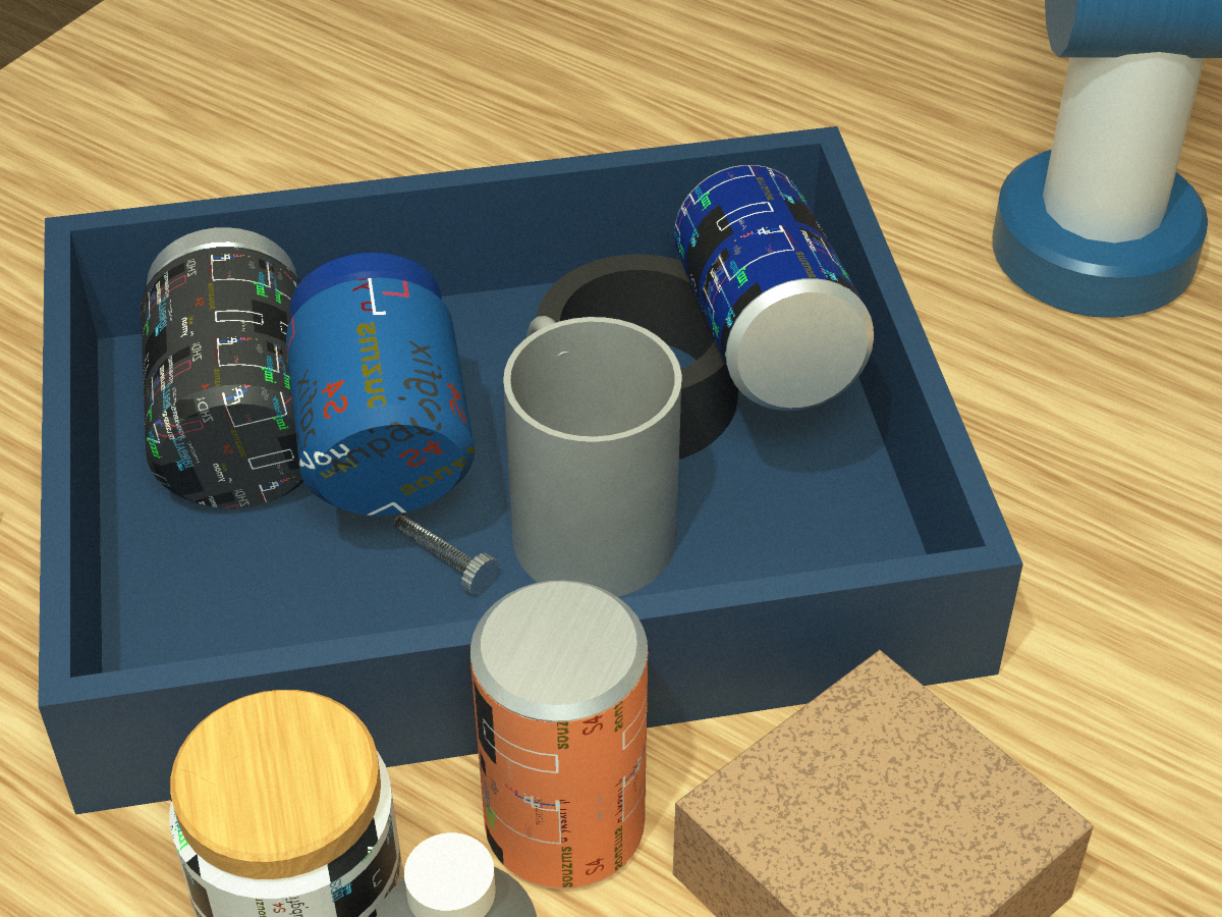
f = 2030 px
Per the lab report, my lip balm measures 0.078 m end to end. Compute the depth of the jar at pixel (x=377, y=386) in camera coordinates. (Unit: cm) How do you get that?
Real span ≈ 11.7 cm
Endpoints: (355, 254), (395, 513)
Span in pixels = sqrt((395 - 355)^2 + (513 - 254)^2) = 262 px
Depth = focal length * real span / span in pixels = 2030 * 11.7 / 262 = 90.7 cm
